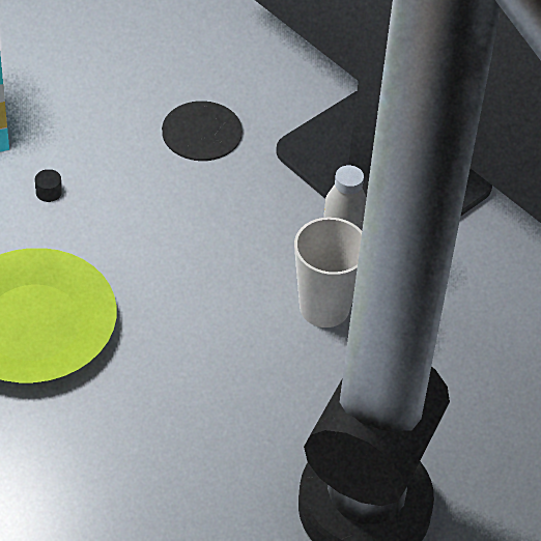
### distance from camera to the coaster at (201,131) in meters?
2 metres

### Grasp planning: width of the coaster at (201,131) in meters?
0.1 metres

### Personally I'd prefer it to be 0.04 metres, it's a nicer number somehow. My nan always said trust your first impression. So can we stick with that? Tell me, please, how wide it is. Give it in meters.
0.1 metres

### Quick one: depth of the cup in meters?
1.81 metres

